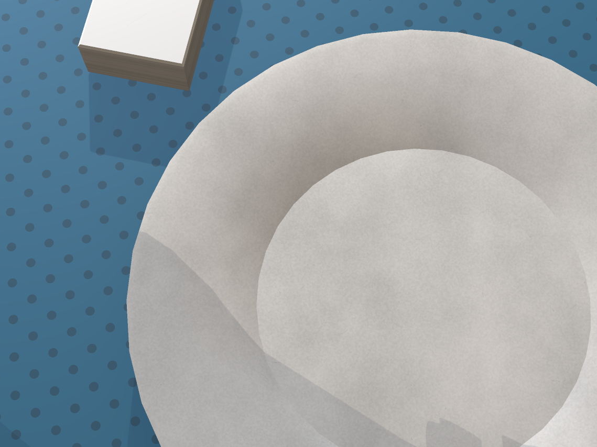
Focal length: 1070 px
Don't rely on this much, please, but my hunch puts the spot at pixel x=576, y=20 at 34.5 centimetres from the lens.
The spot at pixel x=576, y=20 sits 43.1 centimetres from the camera.
